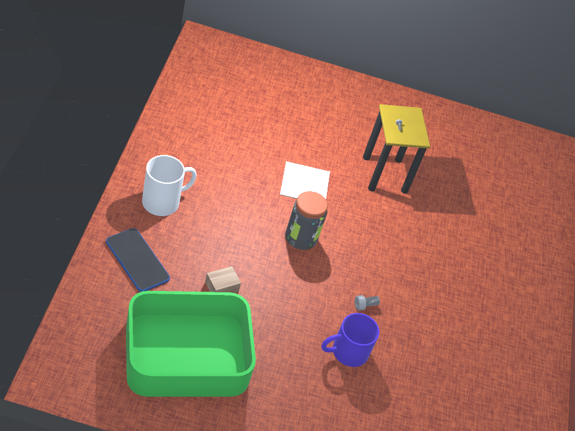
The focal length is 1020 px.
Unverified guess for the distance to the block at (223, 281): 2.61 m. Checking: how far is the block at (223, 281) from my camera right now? 2.08 m
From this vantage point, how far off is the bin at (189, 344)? 2 m
